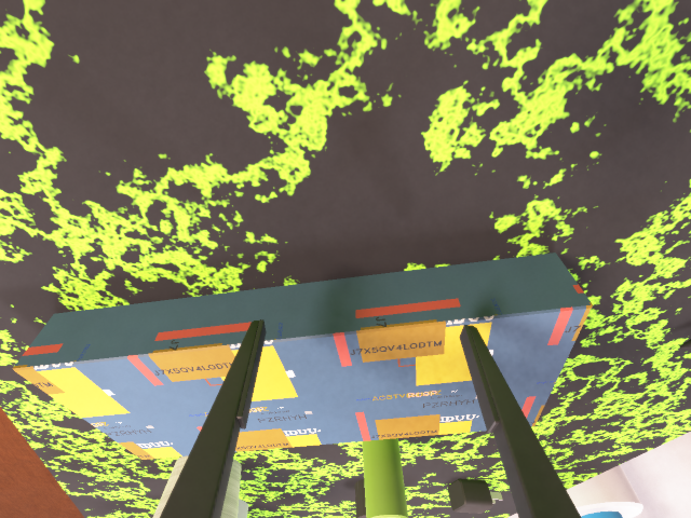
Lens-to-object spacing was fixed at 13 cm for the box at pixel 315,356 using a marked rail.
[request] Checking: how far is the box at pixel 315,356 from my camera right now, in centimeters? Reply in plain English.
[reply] 13 centimetres.
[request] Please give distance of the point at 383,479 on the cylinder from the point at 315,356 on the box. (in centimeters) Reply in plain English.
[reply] I get 11.9 centimetres.
